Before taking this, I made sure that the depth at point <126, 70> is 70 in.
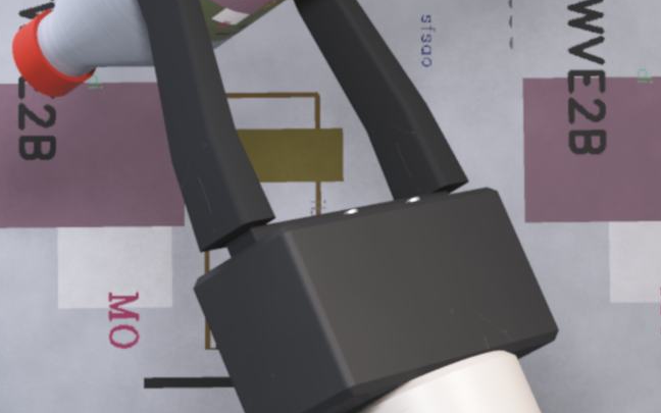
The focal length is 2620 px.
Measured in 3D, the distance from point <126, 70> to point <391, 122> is 20.5 in.
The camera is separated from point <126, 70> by 70 in.
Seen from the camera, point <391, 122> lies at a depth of 50.7 in.
